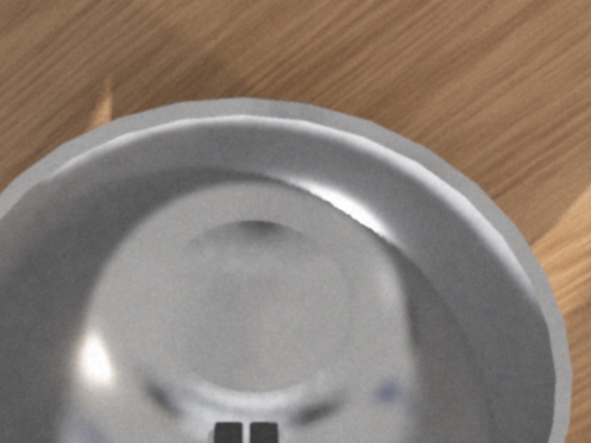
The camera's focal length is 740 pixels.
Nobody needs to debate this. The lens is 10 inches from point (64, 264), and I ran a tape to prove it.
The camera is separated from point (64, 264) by 10 inches.
